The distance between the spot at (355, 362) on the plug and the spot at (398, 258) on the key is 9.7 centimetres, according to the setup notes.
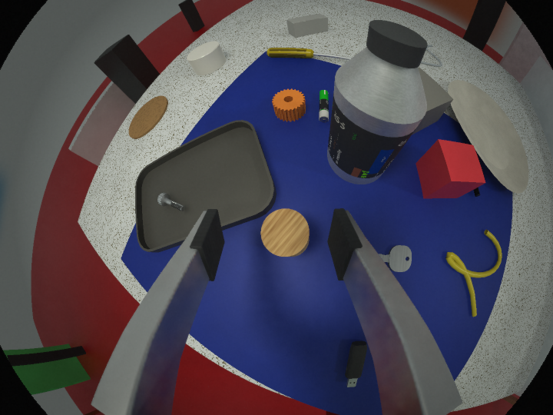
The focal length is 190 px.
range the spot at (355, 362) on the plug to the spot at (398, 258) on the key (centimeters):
9.7
